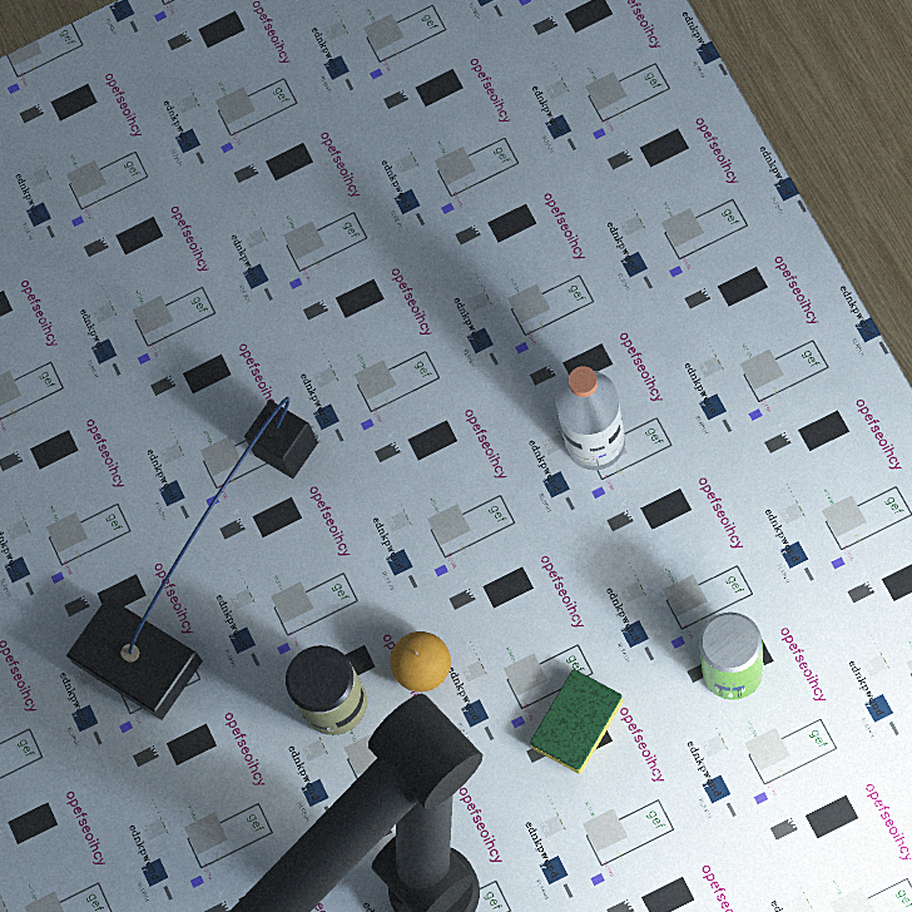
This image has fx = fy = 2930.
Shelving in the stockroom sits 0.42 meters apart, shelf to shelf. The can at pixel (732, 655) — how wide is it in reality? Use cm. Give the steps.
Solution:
Depth ≈ 306.1 cm
Edges: (701, 657), (762, 654)
Size in pixels = sqrt((762 - 701)^2 + (657 - 654)^2) = 61 px
Physical size = depth * size in pixels / focal length = 306.1 * 61 / 2930 = 6.4 cm
